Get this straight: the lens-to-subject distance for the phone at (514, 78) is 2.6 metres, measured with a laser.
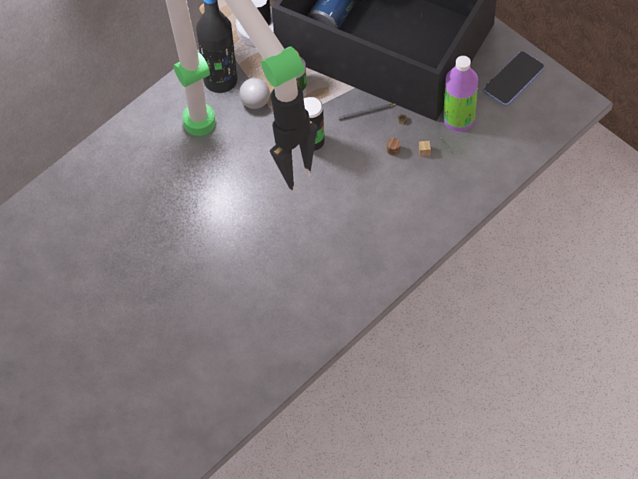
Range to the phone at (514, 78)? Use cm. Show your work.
Distance = 260.0 cm (from the question)
There's nothing to calculate: the depth is 260.0 cm.
